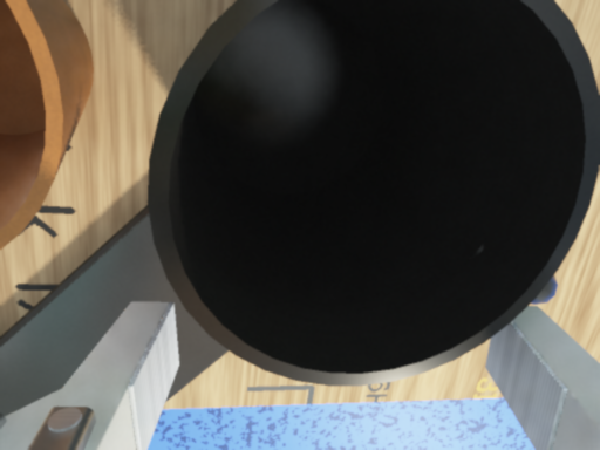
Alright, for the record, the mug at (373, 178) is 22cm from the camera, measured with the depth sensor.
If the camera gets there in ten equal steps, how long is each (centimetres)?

2.2cm

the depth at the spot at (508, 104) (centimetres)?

12.9cm

